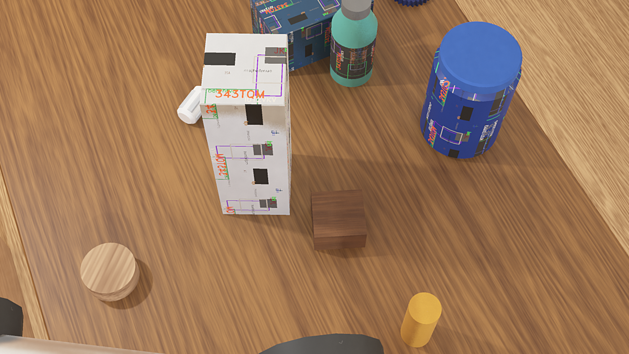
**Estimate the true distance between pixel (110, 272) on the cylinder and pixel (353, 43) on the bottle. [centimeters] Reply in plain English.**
The segment joining pixel (110, 272) on the cylinder and pixel (353, 43) on the bottle has a length of 33.2 cm.

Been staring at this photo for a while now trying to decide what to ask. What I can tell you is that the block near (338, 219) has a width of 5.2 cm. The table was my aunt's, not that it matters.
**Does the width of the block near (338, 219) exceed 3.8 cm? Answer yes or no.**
Yes.

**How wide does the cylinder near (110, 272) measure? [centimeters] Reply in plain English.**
Width-wise, the cylinder near (110, 272) comes in at 5.1 cm.

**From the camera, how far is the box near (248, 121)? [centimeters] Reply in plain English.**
The z-distance from the camera to the box near (248, 121) is 64.9 cm.

